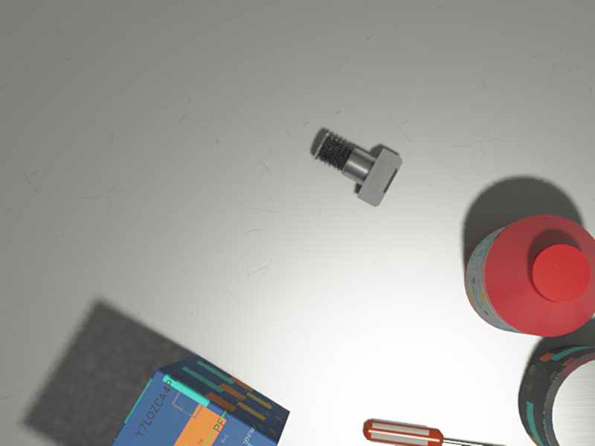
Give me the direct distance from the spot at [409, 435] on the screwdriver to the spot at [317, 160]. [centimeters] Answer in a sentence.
The Euclidean distance from the spot at [409, 435] on the screwdriver to the spot at [317, 160] measures 18.6 cm.
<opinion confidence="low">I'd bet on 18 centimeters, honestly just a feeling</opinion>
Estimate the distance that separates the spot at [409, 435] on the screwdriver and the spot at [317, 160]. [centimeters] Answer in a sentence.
From the spot at [409, 435] on the screwdriver to the spot at [317, 160] it is 18.6 cm.
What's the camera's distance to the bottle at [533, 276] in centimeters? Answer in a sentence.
Relative to the camera, the bottle at [533, 276] sits at a depth of 66.6 cm.
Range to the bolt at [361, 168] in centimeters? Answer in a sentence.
The distance between the lens and the bolt at [361, 168] is 80.9 cm.
